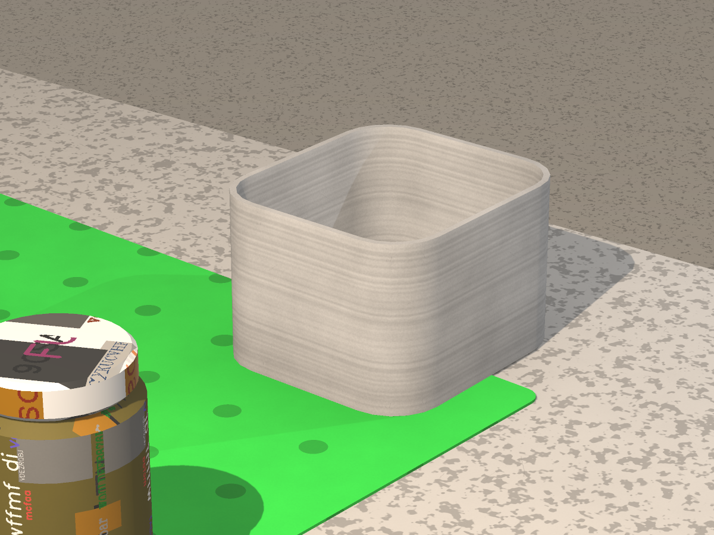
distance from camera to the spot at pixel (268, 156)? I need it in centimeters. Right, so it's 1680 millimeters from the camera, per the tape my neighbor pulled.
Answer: 168cm
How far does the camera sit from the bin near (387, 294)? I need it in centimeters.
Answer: 127.3cm
